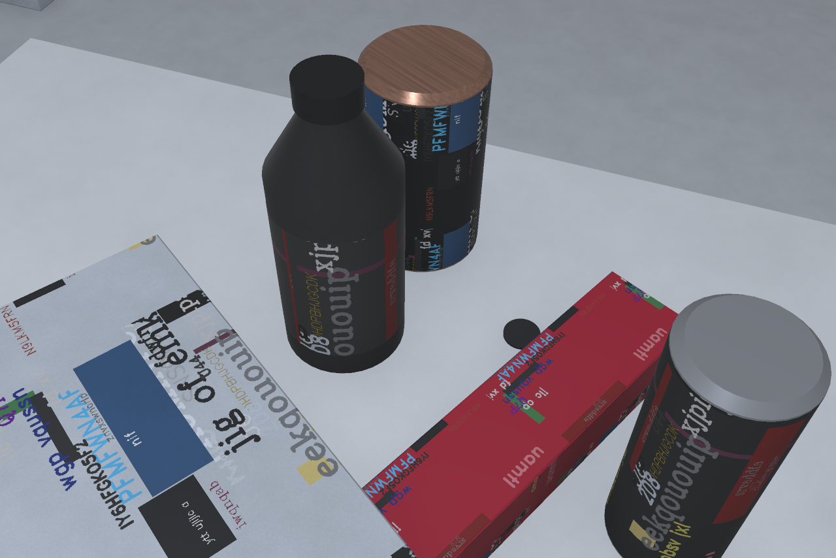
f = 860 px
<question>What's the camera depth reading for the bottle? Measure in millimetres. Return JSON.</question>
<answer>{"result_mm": 361}</answer>
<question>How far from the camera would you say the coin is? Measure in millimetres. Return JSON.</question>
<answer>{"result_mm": 458}</answer>
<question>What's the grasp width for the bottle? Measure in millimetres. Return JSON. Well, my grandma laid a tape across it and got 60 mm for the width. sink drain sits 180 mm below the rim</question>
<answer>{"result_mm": 60}</answer>
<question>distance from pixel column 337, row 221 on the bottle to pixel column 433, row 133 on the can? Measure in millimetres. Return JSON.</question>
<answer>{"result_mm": 78}</answer>
